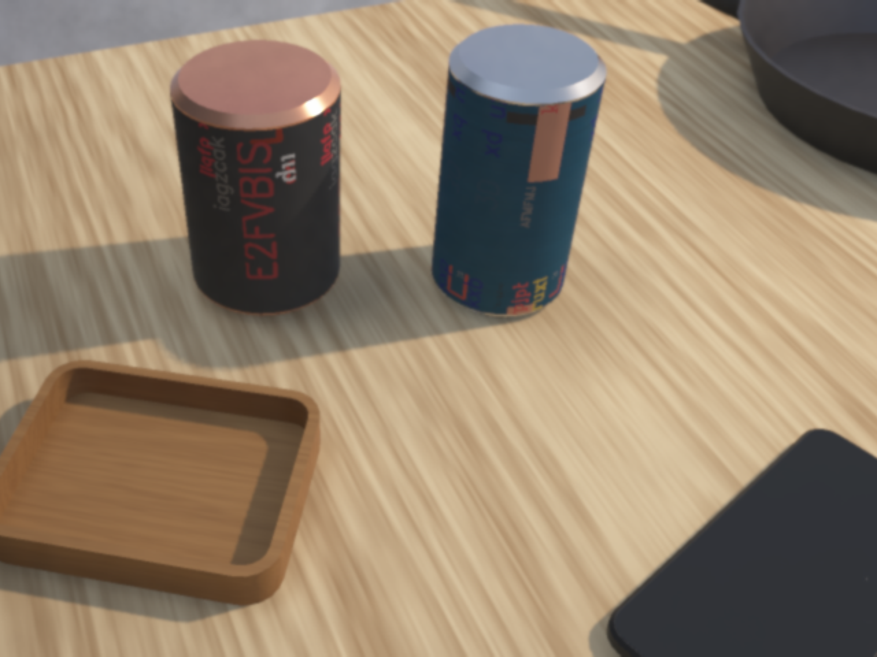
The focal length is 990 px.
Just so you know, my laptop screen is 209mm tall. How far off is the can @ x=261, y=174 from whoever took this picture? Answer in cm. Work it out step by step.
Physical span ~ 12.5 cm
Endpoints: (255, 40), (255, 314)
Span in pixels = 314 - 40 = 274 px
Depth = focal length * physical span / span in pixels = 990 * 12.5 / 274 = 45.2 cm
